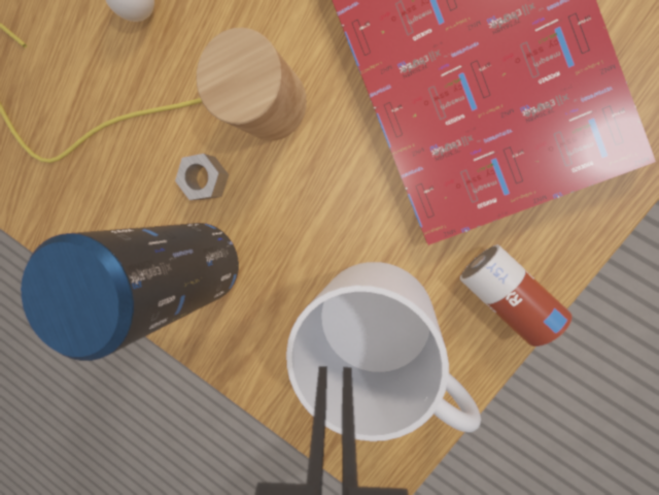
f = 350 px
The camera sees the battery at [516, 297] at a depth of 8.4 inches.
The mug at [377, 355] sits 10.5 inches from the camera.
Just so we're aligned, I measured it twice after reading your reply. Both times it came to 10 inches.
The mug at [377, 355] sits 10 inches from the camera.
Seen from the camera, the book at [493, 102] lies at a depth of 8.3 inches.
